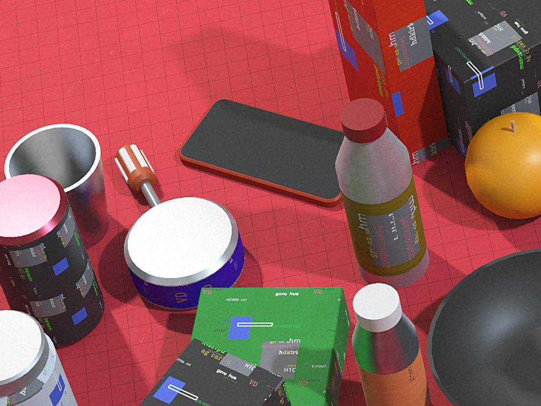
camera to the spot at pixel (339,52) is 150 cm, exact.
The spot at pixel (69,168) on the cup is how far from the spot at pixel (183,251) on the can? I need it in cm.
11
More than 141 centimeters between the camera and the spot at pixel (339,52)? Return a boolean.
True
